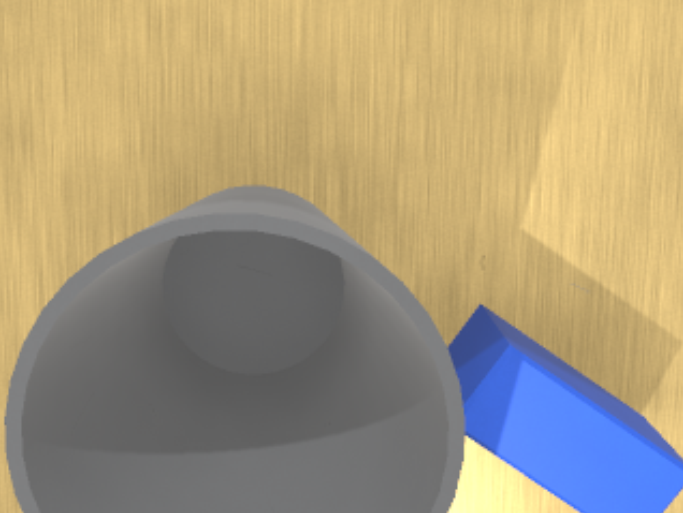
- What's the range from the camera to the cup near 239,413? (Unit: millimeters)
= 264
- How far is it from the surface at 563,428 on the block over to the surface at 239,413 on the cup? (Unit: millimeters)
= 84
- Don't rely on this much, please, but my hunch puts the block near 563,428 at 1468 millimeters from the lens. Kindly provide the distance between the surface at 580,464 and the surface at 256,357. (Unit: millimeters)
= 93
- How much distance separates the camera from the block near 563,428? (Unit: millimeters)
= 256
